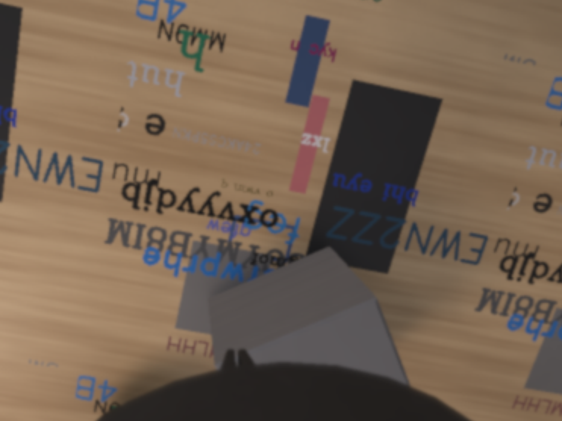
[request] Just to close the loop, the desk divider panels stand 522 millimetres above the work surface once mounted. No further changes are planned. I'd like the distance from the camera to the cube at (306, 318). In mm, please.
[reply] 165 millimetres
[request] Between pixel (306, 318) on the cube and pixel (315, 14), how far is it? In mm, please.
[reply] 111 millimetres
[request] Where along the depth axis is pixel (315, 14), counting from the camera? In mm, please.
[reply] 192 millimetres
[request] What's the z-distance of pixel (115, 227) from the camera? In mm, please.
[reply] 196 millimetres
